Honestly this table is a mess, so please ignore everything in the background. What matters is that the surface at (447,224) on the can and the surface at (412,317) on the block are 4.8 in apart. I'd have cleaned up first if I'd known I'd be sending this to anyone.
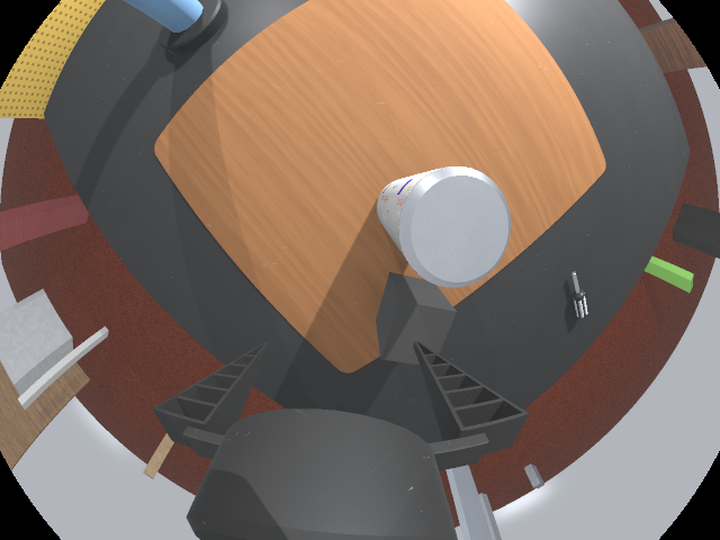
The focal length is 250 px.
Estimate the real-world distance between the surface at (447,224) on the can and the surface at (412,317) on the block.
4.8 in
